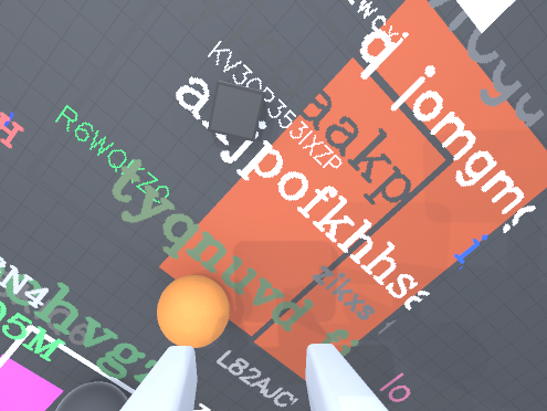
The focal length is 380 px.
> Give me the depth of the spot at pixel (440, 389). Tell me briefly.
That's 26.3 cm.
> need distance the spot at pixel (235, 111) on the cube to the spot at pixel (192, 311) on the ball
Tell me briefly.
9.9 cm
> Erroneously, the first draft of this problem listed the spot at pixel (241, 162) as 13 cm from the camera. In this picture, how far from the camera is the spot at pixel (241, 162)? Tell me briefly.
I'd say 20.2 cm.
